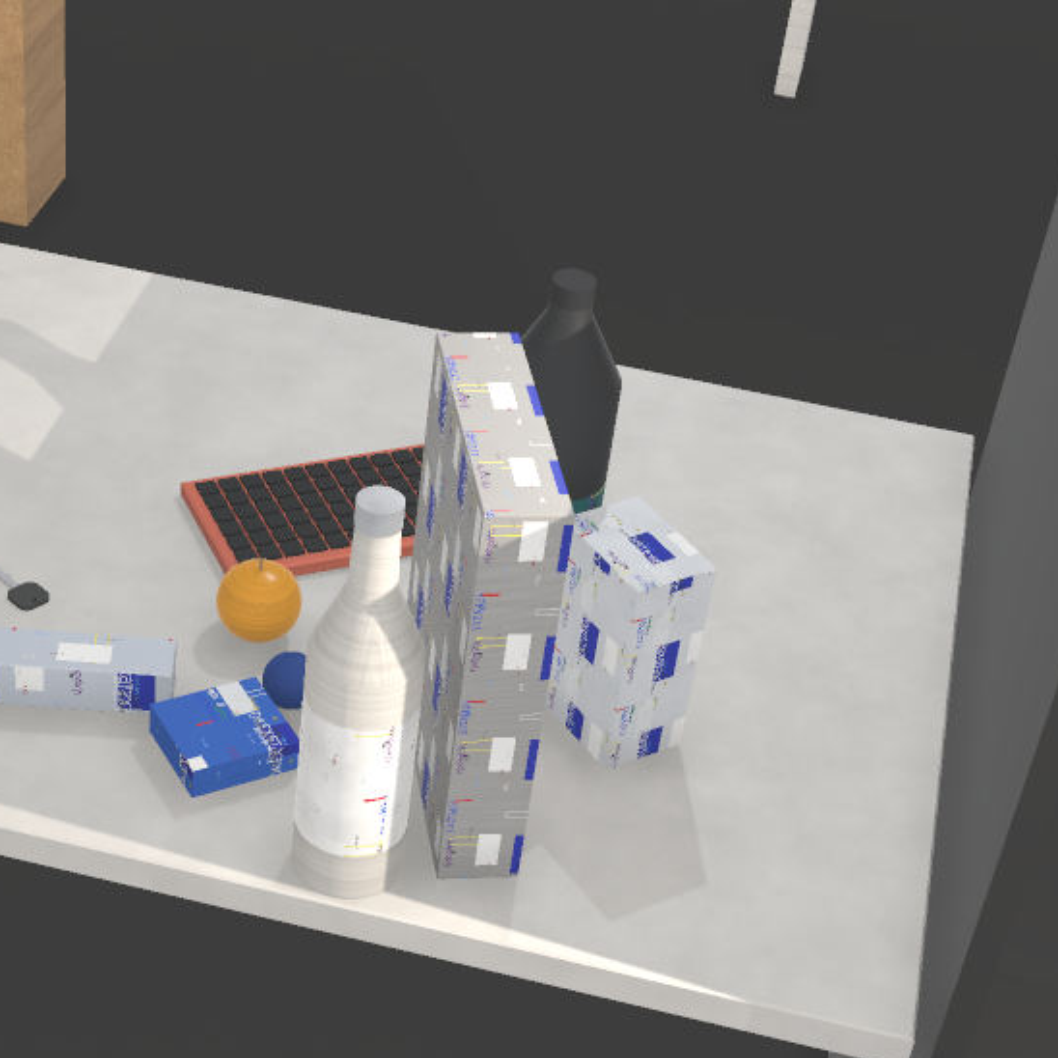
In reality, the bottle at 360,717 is 0.07m wide.
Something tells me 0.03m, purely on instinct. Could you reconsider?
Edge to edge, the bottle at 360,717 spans 0.07m.
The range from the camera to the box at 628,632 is 1.62m.
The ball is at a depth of 1.7m.
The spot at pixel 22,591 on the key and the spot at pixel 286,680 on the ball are 0.24m apart.
